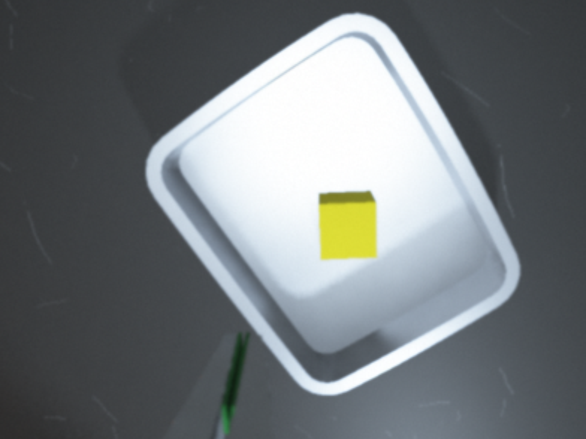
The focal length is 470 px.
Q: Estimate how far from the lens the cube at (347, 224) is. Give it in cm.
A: 23.5
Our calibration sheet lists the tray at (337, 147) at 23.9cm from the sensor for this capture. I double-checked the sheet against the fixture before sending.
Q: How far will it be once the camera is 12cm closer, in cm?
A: 11.9
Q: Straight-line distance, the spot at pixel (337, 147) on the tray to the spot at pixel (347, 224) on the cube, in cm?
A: 4.4
